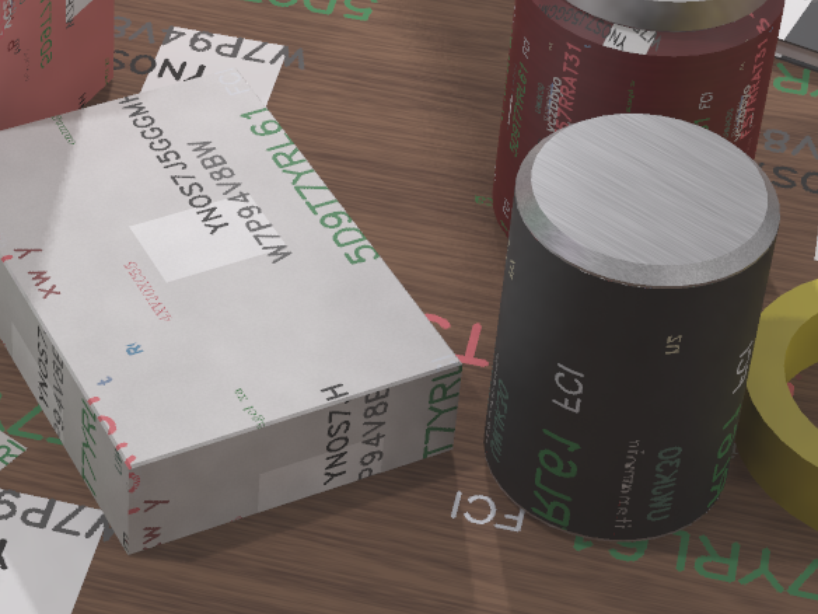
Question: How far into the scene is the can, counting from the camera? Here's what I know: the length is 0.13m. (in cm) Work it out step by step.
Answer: Actual span ≈ 13.0 cm (from the question)
Edge pixels: (580, 535), (664, 116)
Span in pixels = √((664 − 580)² + (535 − 116)²) = 427 px
Focal length ≈ 2810 px
Depth = focal length × actual span ÷ span in pixels = 2810 × 13.0 ÷ 427 = 85.6 cm
